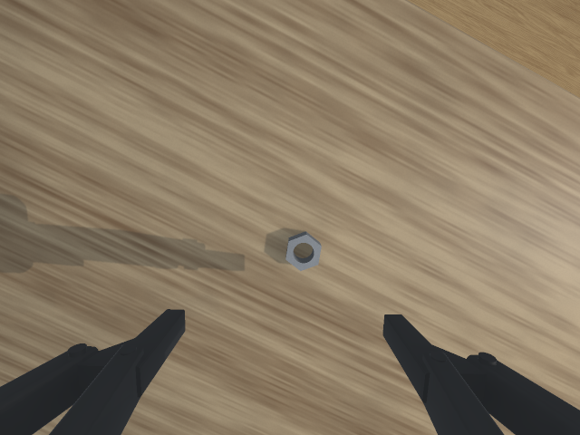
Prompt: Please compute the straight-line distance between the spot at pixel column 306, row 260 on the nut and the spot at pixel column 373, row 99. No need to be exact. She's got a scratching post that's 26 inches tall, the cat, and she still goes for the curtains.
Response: Somewhere around 4 inches.

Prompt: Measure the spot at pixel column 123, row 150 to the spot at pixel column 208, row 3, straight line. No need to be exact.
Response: About 4 inches, straight-line.

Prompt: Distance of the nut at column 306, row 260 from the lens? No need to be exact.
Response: Around 6 inches.

